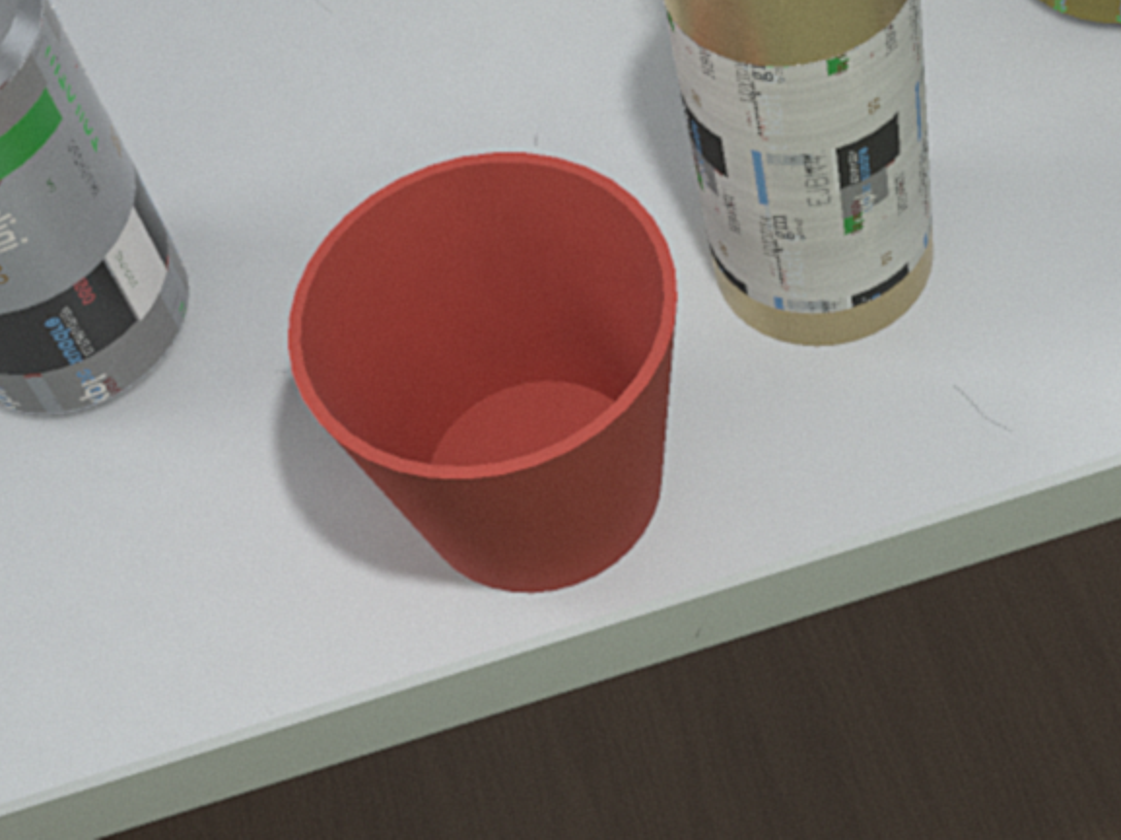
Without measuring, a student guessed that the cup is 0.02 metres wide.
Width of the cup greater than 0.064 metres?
Yes.
